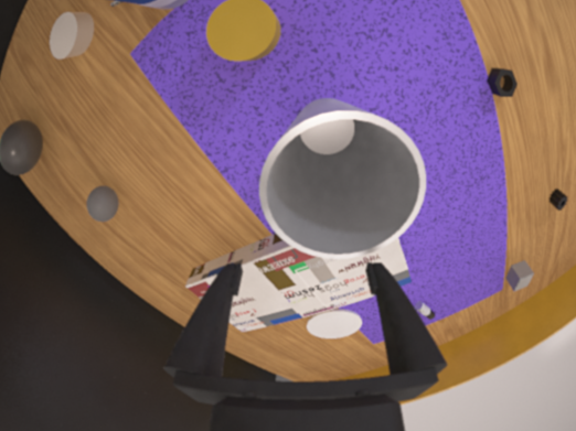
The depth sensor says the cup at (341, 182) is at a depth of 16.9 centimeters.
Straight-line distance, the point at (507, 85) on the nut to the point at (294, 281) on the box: 29.3 centimeters.
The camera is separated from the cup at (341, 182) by 16.9 centimeters.
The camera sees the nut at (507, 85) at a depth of 14.2 centimeters.
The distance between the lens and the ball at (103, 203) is 21.5 centimeters.
